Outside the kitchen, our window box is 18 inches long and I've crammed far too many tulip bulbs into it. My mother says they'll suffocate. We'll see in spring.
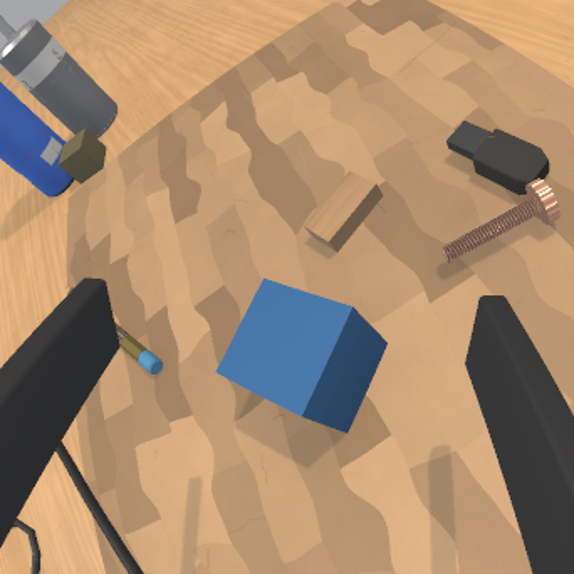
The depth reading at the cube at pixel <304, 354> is 6.2 inches.
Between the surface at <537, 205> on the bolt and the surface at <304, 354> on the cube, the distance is 4.4 inches.
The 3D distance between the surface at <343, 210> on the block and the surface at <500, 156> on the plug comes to 3.1 inches.
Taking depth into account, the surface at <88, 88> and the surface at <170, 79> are 3.2 inches apart.
